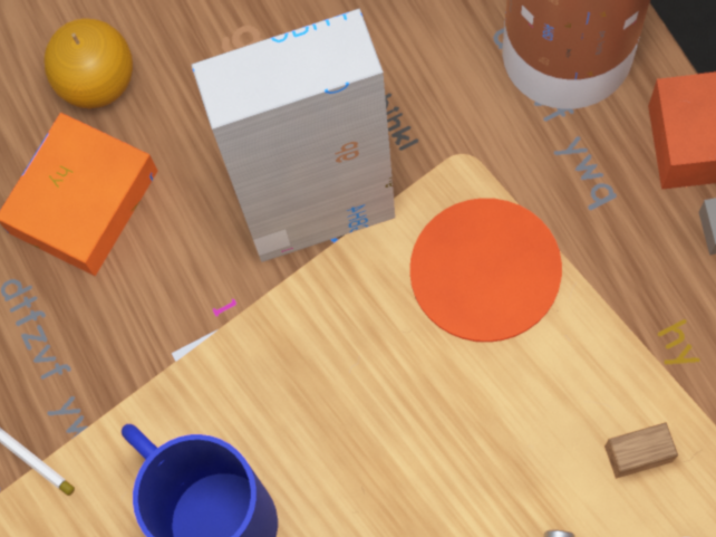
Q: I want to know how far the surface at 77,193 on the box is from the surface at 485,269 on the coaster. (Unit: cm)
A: 27.4
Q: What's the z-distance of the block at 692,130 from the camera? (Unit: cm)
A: 82
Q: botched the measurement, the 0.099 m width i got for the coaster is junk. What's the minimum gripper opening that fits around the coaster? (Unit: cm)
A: 9.8
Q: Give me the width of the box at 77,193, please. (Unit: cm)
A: 7.6
